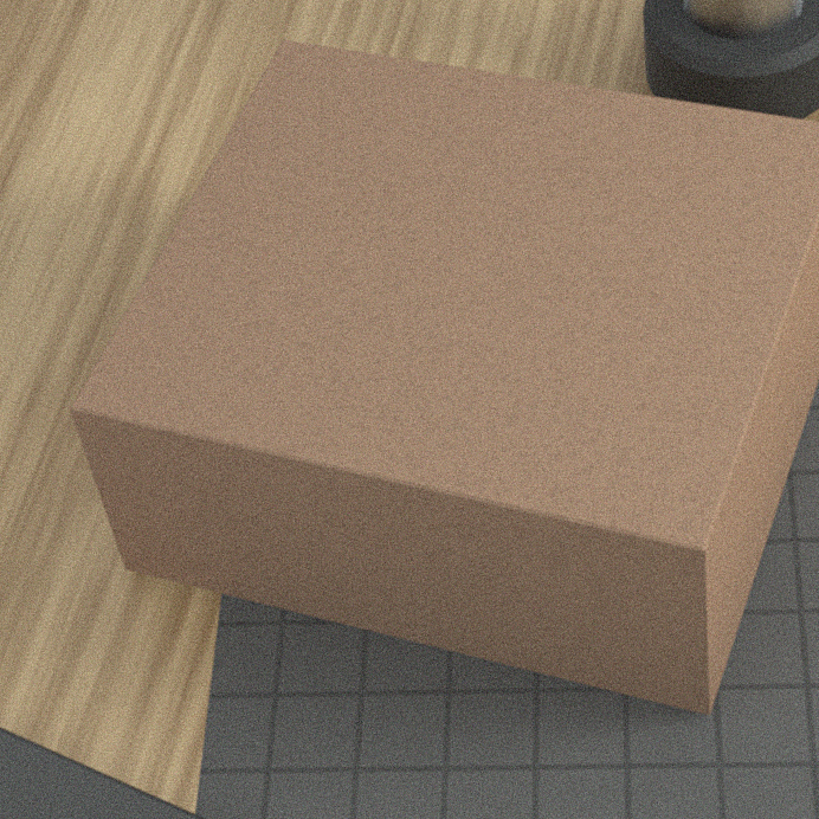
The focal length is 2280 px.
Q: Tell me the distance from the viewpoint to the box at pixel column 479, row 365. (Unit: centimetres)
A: I'd say 66.5 centimeters.
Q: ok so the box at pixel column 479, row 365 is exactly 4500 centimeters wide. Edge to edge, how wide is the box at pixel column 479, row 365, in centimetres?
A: I think there's been a mix-up: it looks like 21.2 centimeters, not 4500 centimeters.
